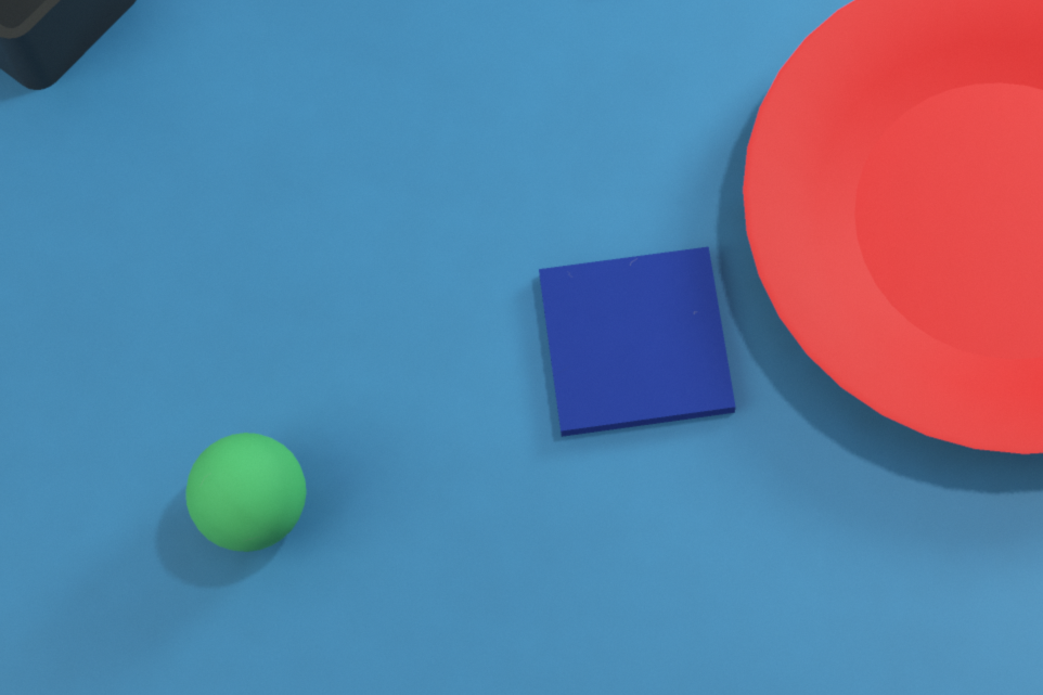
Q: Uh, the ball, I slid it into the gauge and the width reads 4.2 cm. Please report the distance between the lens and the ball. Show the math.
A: Actual size = 4.2 cm (your figure)
Endpoints: (193, 466), (298, 518)
Size in pixels = √((298 − 193)² + (518 − 466)²) = 117 px
Focal length ≈ 2320 px
Distance = focal length × actual size ÷ size in pixels = 2320 × 4.2 ÷ 117 = 83.3 cm
